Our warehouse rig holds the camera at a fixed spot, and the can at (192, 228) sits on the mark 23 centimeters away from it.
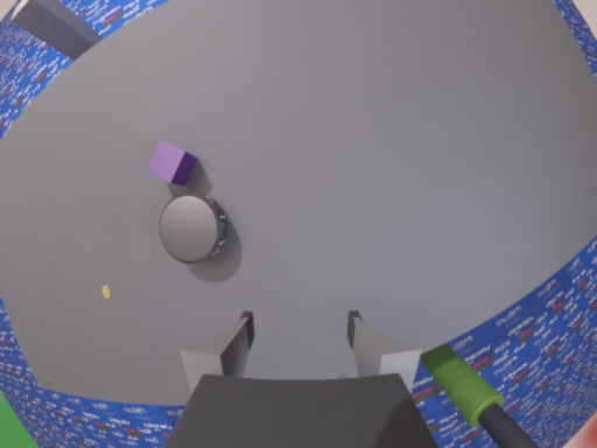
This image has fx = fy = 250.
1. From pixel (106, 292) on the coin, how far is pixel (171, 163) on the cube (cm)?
About 21 centimeters
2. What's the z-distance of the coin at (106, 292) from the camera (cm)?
About 26 centimeters
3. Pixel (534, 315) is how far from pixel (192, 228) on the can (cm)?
About 145 centimeters
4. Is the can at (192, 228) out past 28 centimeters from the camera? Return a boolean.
False
